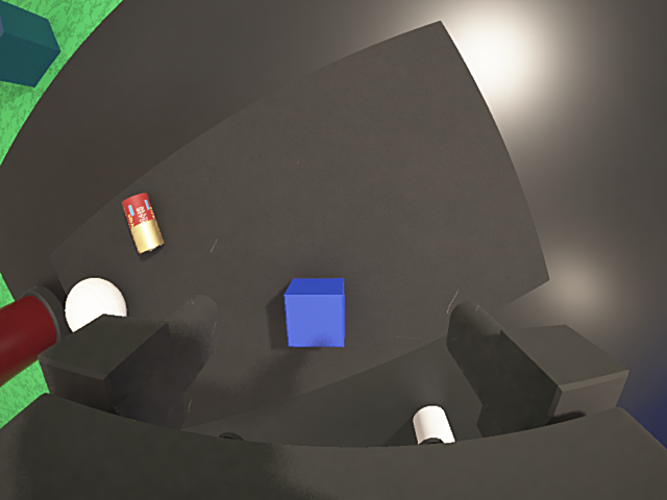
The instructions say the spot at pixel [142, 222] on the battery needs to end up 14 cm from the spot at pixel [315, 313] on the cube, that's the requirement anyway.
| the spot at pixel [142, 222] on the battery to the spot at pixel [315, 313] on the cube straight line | 17.1 cm |
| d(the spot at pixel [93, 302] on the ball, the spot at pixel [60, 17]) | 155.9 cm |
